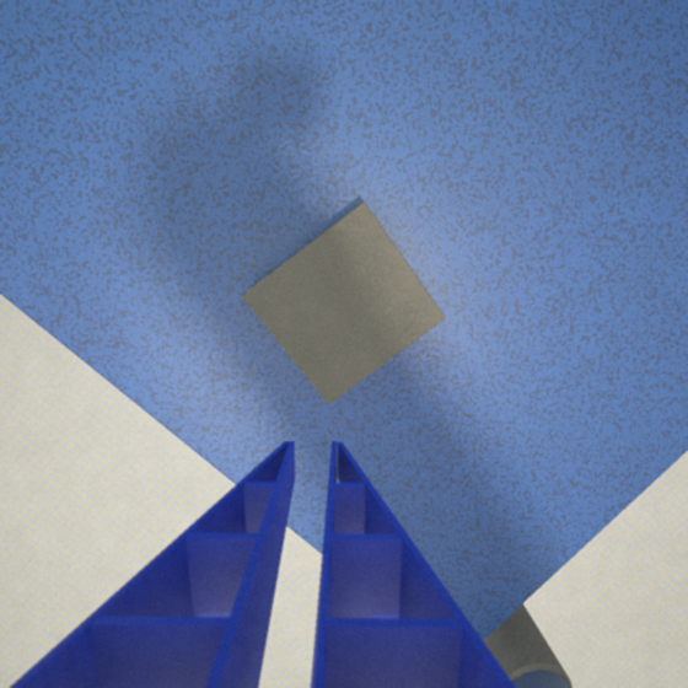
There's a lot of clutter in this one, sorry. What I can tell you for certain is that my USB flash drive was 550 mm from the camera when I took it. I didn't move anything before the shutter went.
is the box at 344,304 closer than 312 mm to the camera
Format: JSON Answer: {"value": false}
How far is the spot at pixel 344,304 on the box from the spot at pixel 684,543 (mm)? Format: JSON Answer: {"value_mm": 1435}
